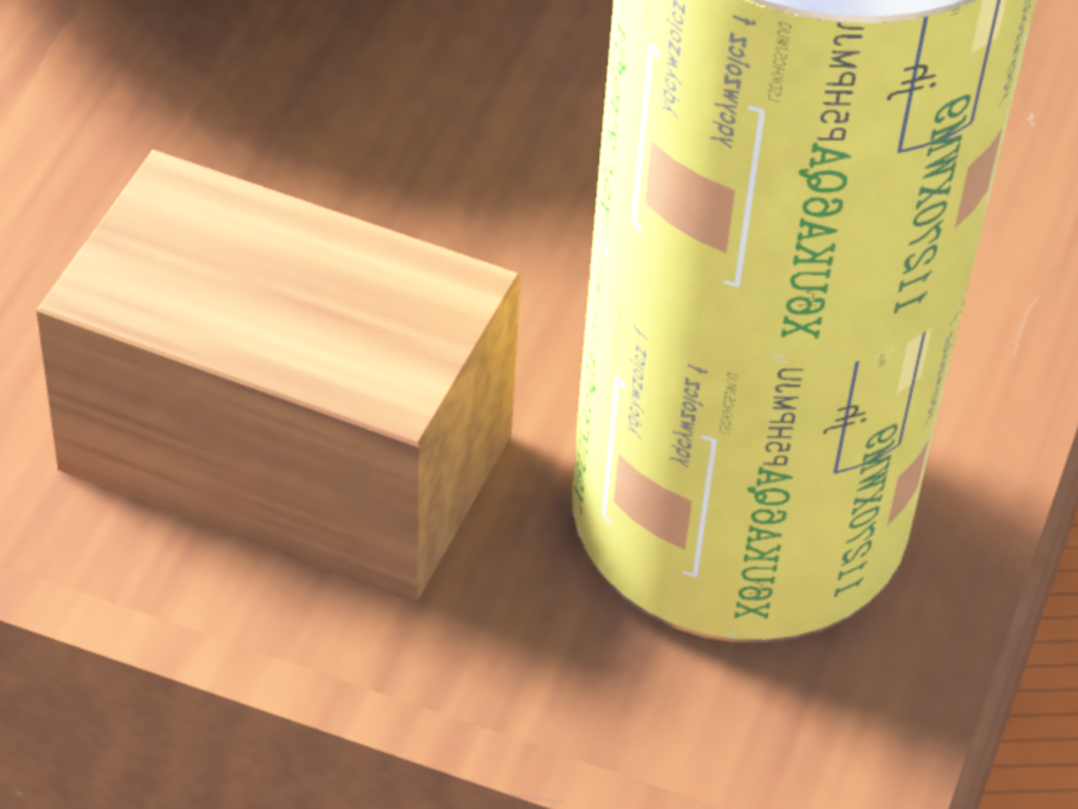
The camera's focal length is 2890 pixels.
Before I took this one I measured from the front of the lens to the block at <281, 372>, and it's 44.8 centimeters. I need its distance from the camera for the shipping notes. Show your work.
Depth ≈ 44.8 cm (your figure)
Answer: 44.8 cm
